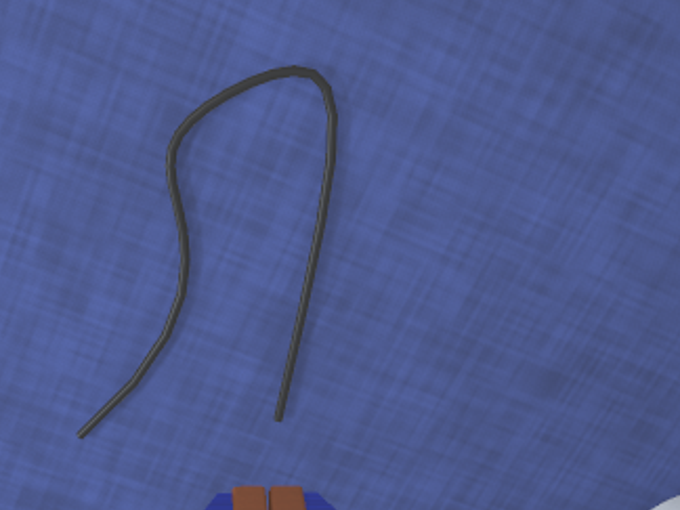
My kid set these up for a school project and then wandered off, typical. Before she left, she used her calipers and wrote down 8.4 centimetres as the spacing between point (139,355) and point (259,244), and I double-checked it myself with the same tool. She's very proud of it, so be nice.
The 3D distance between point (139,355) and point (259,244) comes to 8.4 centimetres.
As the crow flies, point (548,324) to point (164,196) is 20.7 centimetres.
